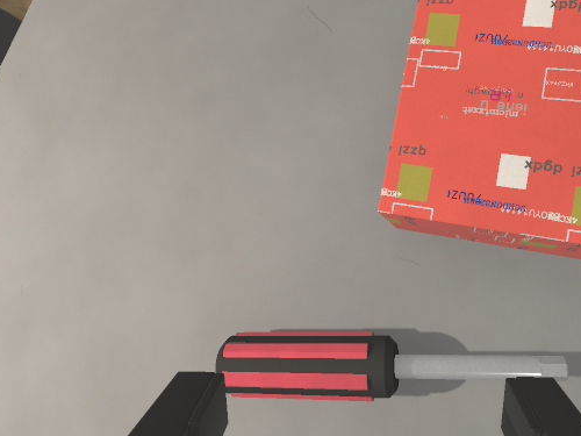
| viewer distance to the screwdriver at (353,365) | 18.2 centimeters |
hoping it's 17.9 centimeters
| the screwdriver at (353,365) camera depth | 18.2 centimeters |
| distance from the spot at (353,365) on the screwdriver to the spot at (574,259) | 10.4 centimeters |
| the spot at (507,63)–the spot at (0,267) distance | 29.3 centimeters |
